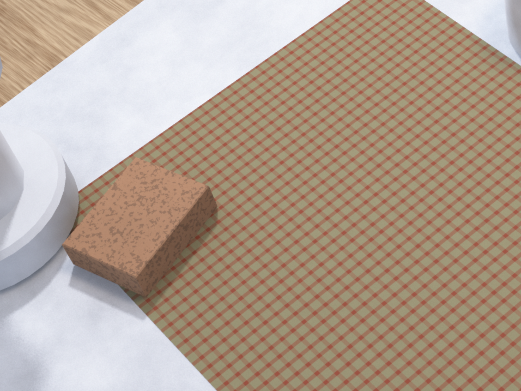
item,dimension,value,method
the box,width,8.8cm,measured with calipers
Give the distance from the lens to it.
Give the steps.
True size = 8.8 cm (as stated)
Opposite edges: (100, 276), (179, 174)
Apparent size = sqrt((179 - 100)^2 + (276 - 174)^2) = 129 px
Focal length: about 1300 px
Depth = focal length * true size / apparent size = 1300 * 8.8 / 129 = 88.7 cm
